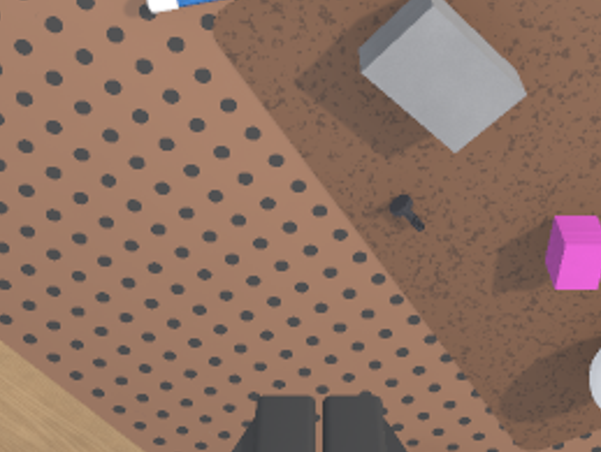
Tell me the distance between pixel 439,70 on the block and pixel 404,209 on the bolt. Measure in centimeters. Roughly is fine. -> 8 centimetres
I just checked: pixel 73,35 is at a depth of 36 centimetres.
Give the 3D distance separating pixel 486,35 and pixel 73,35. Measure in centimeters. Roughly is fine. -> 18 centimetres
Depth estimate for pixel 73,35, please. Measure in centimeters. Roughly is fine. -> 36 centimetres
